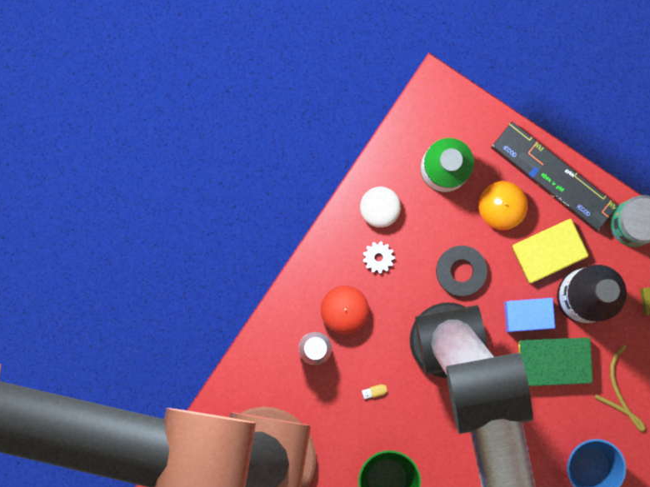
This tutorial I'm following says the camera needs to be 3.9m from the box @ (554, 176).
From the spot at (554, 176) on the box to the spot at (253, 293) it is 0.83m.
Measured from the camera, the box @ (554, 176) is 3.85m away.
